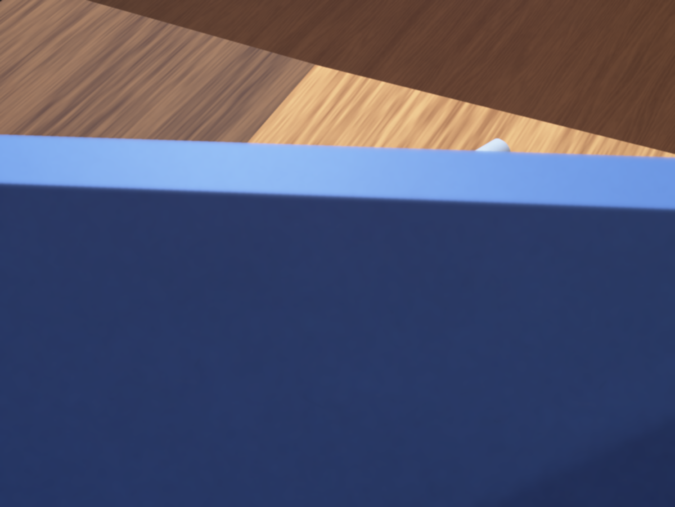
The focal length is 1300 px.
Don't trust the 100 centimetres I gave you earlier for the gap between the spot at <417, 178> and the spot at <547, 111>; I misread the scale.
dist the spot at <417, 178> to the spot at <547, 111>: 127.9 centimetres.
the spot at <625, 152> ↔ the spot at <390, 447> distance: 18.5 centimetres.
